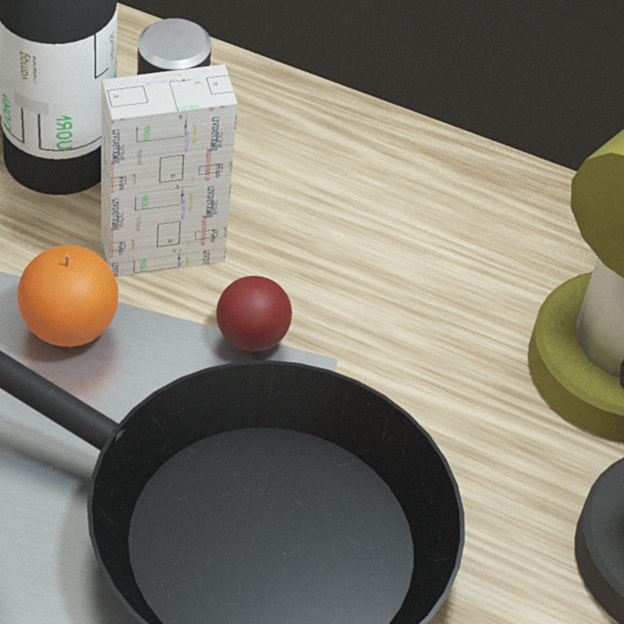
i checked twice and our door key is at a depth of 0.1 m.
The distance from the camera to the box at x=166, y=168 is 1.3 m.
